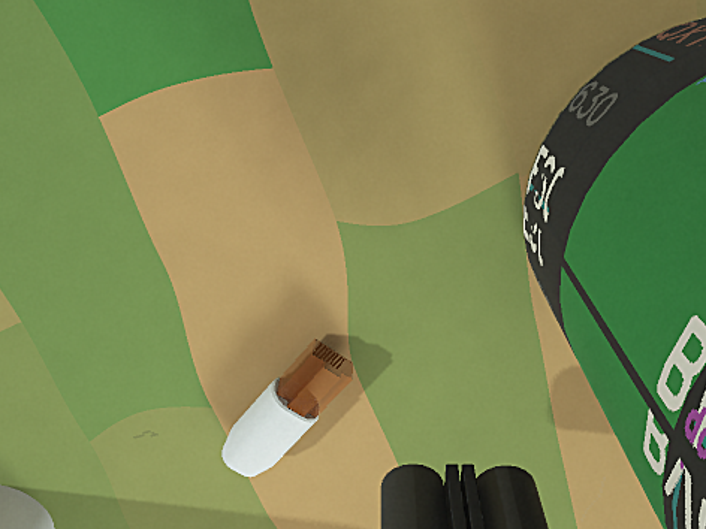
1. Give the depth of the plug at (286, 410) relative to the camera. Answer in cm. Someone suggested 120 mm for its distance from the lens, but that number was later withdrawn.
14.8
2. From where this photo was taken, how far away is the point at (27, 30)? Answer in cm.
12.3
